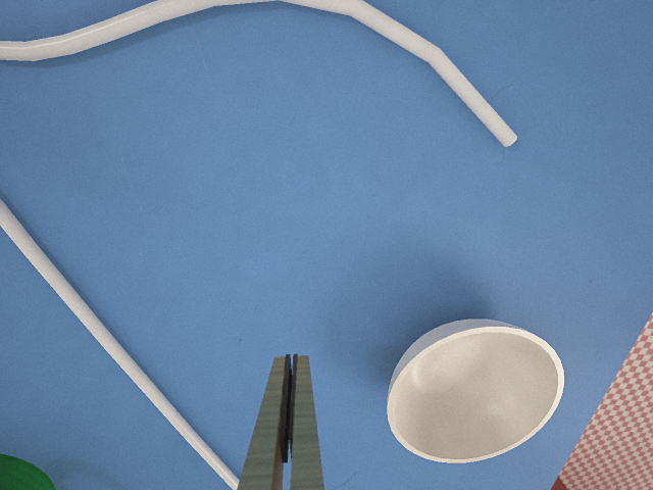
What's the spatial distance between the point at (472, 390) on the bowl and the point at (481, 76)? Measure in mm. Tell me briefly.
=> Around 172 mm.
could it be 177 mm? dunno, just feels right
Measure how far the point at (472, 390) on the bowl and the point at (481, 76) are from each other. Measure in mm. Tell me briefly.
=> About 172 mm.
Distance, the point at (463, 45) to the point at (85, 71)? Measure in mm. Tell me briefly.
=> Just about 153 mm.
